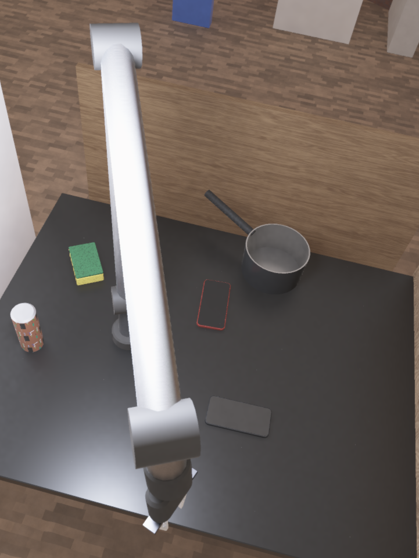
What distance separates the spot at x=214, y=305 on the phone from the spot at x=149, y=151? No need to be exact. Somewhere around 0.57 meters.
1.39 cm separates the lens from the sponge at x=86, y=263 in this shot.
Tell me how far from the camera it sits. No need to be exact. I think there's been a mix-up: it looks like 1.39 meters, not 1.39 cm.
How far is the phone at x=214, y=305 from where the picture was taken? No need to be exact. Maybe 1.38 meters.
